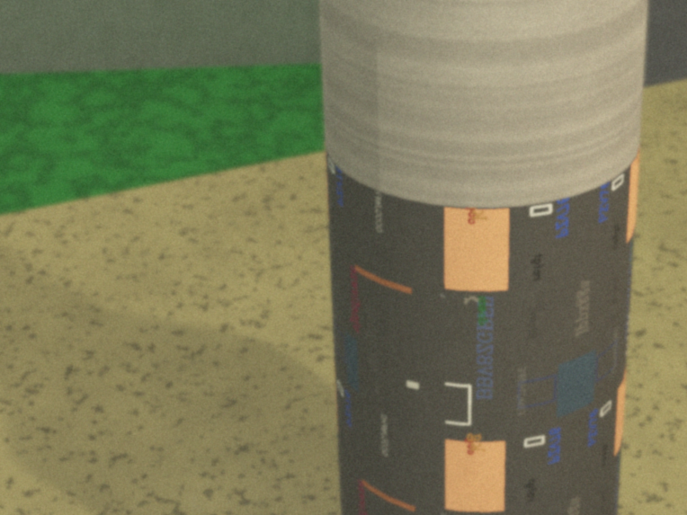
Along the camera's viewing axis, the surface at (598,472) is 40 cm out.
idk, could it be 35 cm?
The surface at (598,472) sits 40 cm from the camera.
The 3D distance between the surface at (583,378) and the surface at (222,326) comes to 24 cm.
